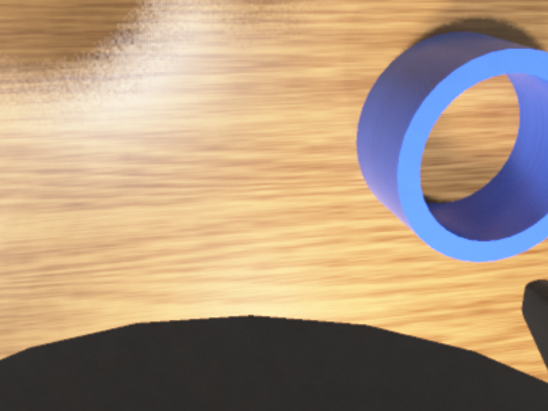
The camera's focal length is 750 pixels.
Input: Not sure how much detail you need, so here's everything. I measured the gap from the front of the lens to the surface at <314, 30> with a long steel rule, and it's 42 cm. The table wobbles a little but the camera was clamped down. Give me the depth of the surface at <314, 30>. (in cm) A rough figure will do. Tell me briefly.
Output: 42 cm from the camera.
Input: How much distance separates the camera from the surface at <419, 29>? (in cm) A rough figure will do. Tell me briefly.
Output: It's 44 cm away.
